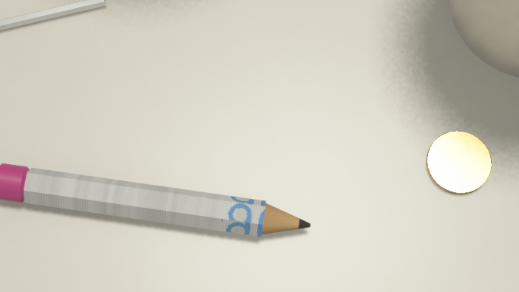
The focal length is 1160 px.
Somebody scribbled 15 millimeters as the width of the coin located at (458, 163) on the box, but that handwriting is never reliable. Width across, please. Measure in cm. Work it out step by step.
Depth ~ 34.0 cm
Edge pixels: (426, 162), (491, 162)
Apparent size = 491 - 426 = 65 px
True size = depth * apparent size / focal length = 34.0 * 65 / 1160 = 1.9 cm
